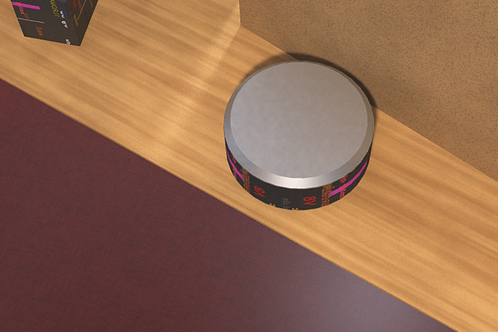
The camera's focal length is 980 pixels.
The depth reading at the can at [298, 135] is 54 cm.
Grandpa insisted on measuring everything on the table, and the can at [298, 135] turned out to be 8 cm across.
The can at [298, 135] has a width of 8 cm.
